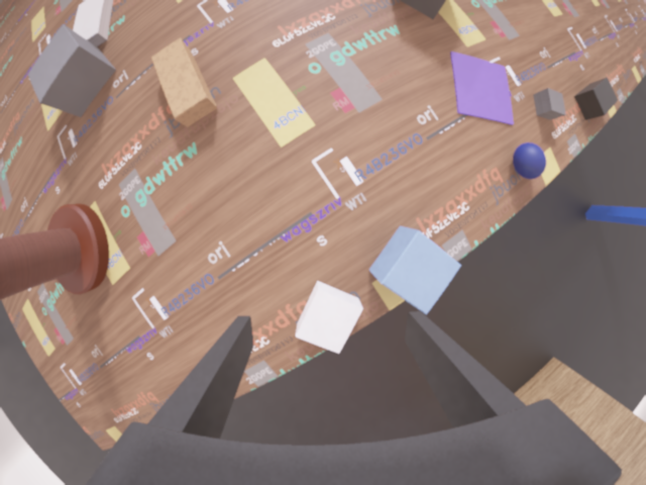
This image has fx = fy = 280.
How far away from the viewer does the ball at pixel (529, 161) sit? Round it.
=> about 18 centimetres
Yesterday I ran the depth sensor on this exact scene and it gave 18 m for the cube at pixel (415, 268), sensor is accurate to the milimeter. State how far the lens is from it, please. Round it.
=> Roughly 18 centimetres. The 18 m figure must have the wrong number or unit.
